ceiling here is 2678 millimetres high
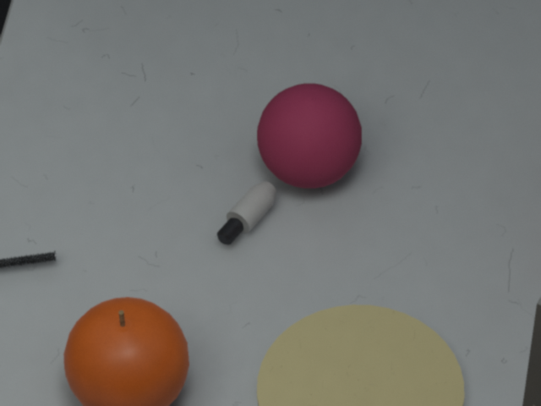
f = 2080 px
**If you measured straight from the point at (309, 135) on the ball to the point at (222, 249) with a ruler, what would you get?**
roughly 77 millimetres

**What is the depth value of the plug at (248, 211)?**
roughly 1104 millimetres

